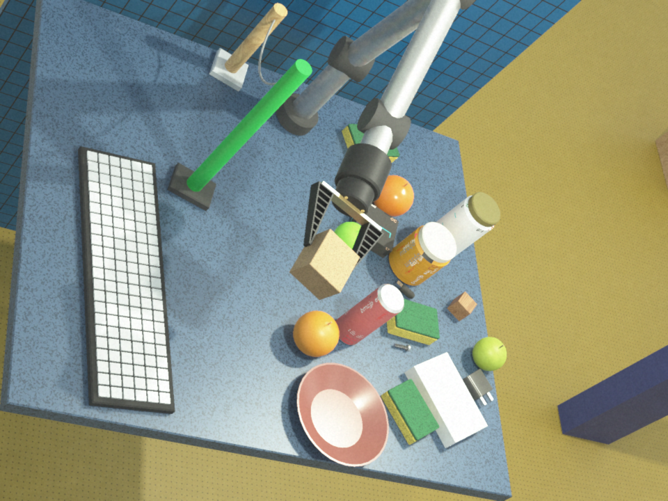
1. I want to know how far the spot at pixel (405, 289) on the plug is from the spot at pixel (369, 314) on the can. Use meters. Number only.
0.21
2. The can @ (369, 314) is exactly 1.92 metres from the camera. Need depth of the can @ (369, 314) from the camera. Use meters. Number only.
1.92
